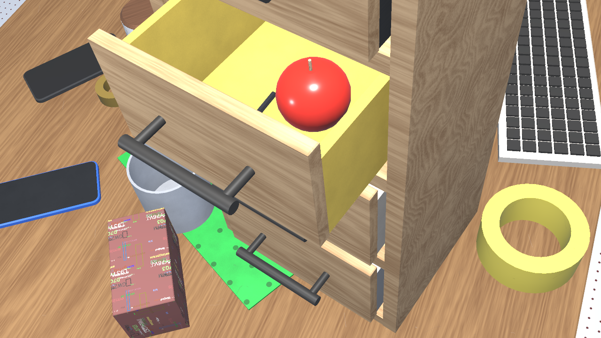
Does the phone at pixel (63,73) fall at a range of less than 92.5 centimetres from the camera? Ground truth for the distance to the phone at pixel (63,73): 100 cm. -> Nope
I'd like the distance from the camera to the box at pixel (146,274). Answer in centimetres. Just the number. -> 71.3
